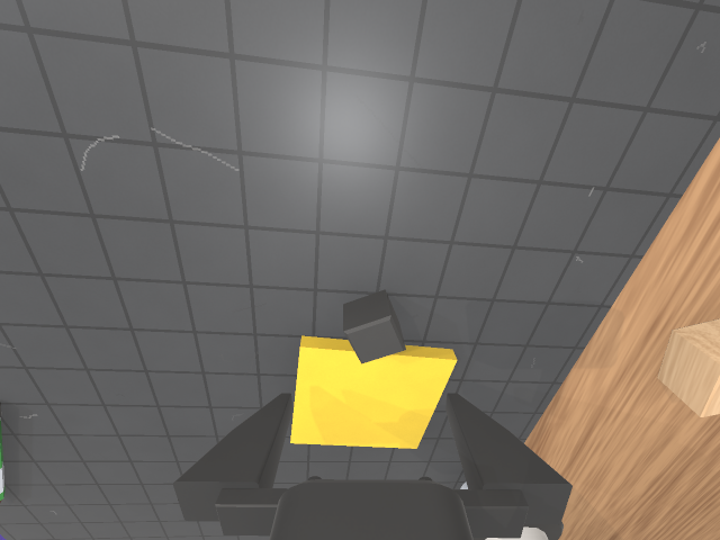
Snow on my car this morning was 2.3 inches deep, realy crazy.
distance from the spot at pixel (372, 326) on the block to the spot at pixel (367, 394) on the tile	2.5 inches
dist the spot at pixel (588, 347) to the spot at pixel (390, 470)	6.5 inches
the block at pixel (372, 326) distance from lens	5.3 inches
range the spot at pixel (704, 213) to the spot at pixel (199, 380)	10.5 inches
